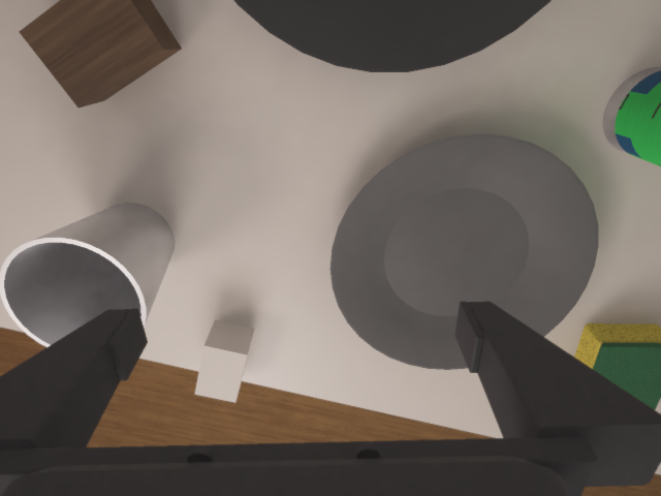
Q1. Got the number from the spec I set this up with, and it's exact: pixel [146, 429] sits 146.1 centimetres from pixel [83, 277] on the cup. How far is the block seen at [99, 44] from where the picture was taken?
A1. About 25.7 centimetres

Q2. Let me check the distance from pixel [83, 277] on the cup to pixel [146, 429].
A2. 146.1 centimetres

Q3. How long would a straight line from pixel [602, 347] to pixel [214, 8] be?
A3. About 39.3 centimetres

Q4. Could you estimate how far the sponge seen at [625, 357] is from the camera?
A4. About 36 centimetres

